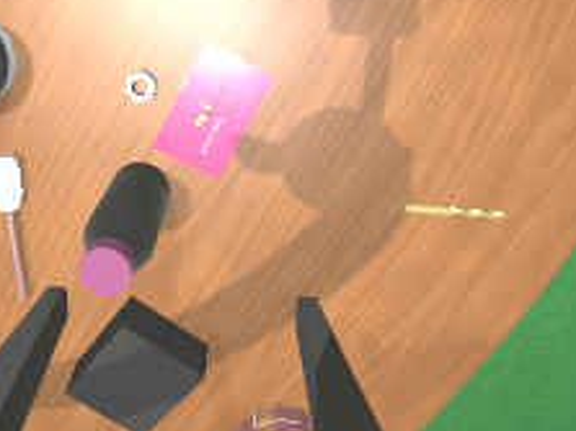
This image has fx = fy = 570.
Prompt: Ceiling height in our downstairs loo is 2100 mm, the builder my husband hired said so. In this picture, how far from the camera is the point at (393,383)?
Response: about 507 mm

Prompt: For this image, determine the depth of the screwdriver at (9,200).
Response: about 385 mm

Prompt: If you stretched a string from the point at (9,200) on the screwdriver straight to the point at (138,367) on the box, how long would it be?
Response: about 161 mm

